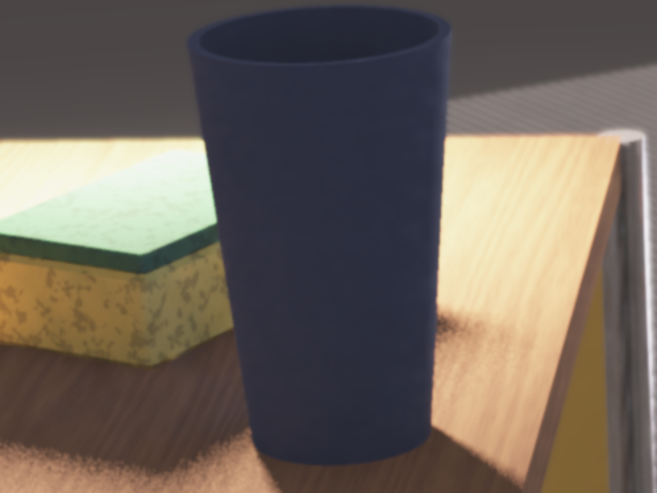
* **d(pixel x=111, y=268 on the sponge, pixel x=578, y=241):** 16.9 cm
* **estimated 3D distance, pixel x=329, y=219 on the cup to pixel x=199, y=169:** 18.2 cm
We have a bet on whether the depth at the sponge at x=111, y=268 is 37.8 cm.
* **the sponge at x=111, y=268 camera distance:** 94.3 cm
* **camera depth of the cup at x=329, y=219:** 84.1 cm
